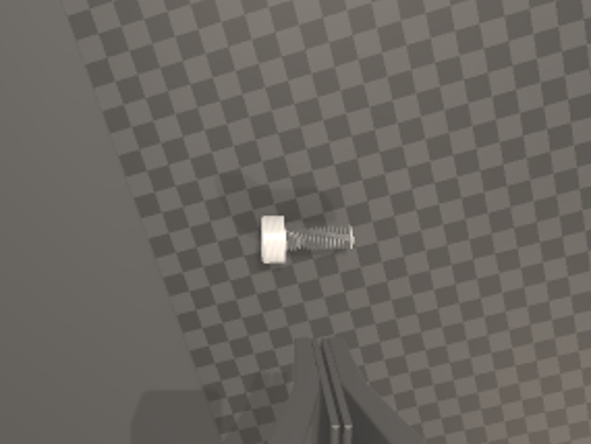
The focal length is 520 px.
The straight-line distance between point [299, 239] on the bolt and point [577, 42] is 15 cm.
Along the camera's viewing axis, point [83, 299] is 27 cm out.
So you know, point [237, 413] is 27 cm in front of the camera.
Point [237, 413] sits 27 cm from the camera.
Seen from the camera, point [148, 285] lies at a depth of 25 cm.
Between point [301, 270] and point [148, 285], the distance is 7 cm.
